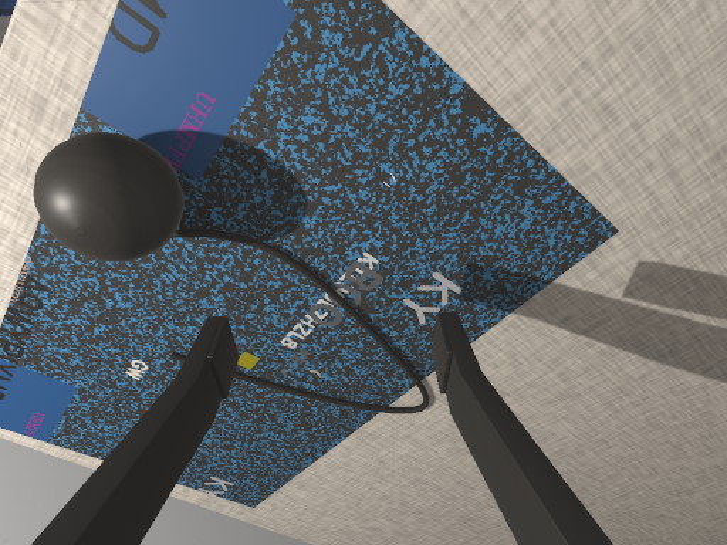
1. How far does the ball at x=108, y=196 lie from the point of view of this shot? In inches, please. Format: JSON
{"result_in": 6.2}
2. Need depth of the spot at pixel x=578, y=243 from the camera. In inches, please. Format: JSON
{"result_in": 9.1}
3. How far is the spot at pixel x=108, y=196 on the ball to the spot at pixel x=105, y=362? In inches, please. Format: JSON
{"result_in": 7.1}
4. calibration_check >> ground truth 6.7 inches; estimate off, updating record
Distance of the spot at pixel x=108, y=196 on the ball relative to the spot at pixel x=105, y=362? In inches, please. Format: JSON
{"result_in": 6.7}
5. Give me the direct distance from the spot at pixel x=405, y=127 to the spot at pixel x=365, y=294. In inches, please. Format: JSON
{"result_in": 3.9}
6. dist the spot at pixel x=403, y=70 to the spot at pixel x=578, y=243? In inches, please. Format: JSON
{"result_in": 5.2}
